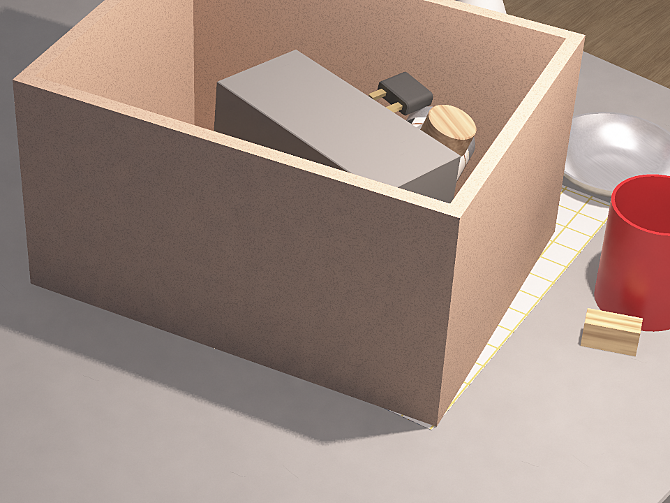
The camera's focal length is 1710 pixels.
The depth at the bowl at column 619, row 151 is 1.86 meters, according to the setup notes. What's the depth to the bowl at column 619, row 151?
1.86 meters, going by the figure you gave.
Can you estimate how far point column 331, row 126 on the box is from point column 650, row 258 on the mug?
It comes to 0.32 meters.
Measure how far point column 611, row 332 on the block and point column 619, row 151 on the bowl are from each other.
Straight line: 0.33 meters.
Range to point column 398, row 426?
1.52 meters from the camera.
